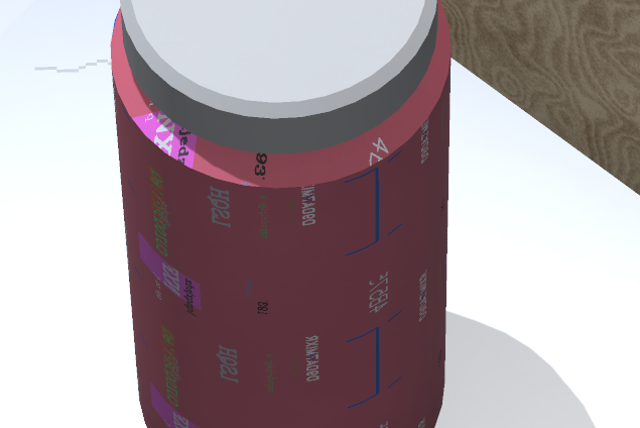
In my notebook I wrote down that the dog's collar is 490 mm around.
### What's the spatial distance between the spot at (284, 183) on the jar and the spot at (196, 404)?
85 mm

